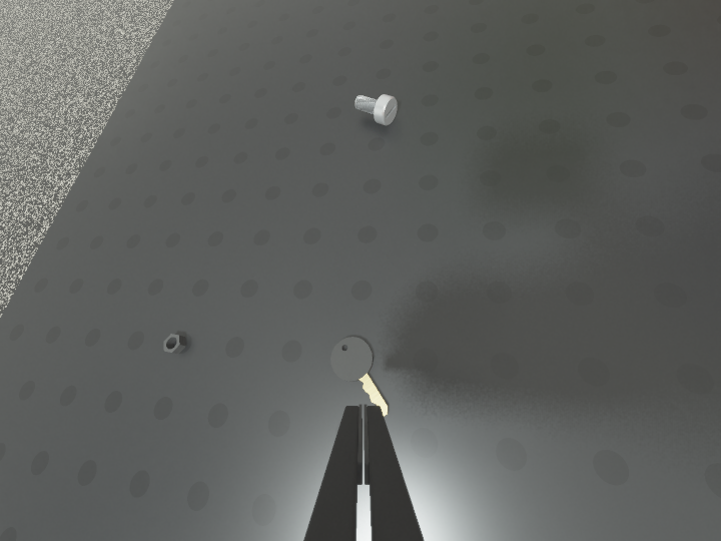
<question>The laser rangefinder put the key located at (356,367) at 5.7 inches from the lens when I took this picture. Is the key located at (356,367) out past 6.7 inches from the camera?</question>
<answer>no</answer>
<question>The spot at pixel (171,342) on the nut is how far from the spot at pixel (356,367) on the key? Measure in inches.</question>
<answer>4.2</answer>
